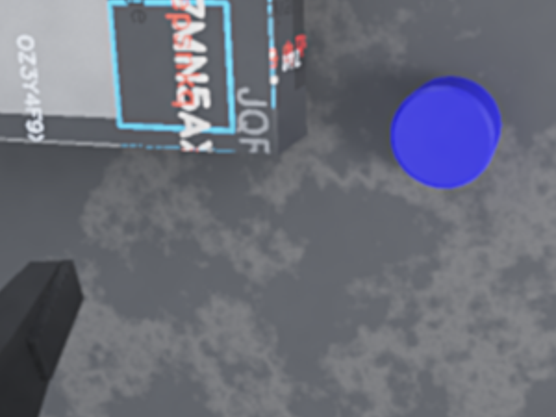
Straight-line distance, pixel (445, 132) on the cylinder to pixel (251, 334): 110 mm.
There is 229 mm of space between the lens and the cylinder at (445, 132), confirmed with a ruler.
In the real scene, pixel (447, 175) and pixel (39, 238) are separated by 160 mm, point to point.
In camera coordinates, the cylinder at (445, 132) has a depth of 229 mm.
